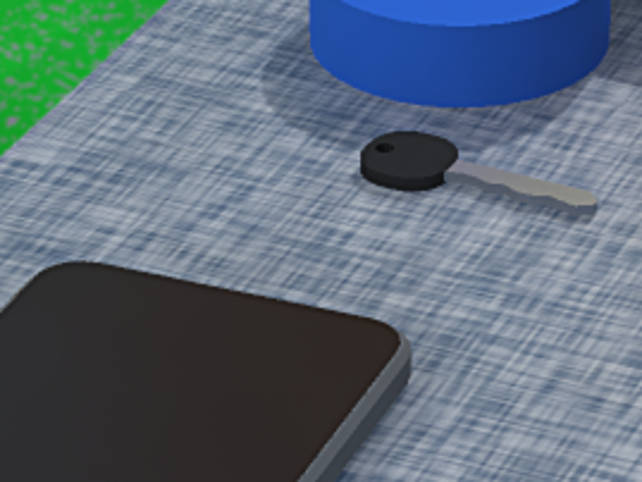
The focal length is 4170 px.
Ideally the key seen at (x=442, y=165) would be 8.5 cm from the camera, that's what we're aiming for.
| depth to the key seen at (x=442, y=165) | 83.4 cm |
